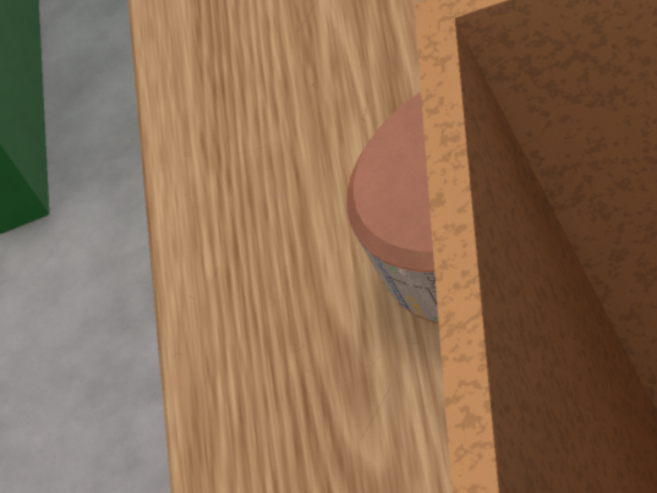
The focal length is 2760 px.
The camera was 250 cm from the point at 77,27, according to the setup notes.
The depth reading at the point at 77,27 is 250 cm.
